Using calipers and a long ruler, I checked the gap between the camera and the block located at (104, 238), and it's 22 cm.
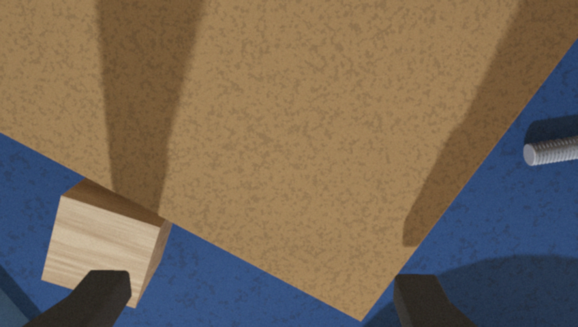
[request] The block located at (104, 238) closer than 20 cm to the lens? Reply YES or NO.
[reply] NO.
